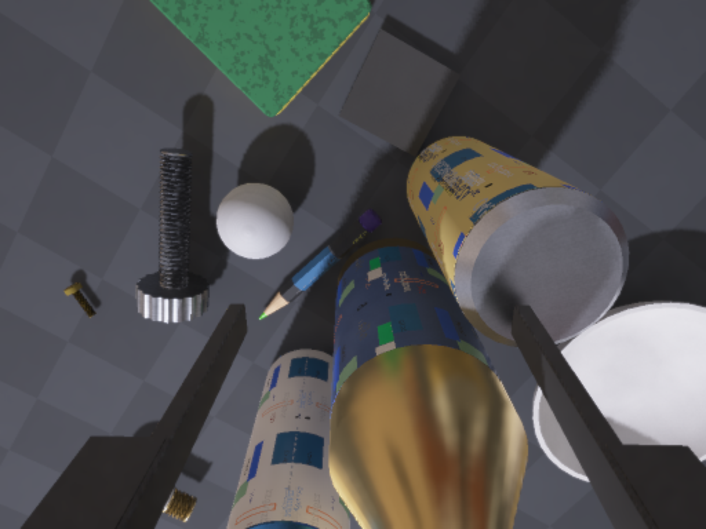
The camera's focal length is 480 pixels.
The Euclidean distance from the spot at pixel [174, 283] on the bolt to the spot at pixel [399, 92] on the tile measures 15.5 cm.
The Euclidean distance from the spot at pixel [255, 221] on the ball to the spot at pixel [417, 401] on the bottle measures 12.8 cm.
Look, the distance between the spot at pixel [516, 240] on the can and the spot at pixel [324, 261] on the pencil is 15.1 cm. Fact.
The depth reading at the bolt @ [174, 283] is 26.4 cm.
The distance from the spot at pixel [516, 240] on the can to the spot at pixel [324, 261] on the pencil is 15.1 cm.
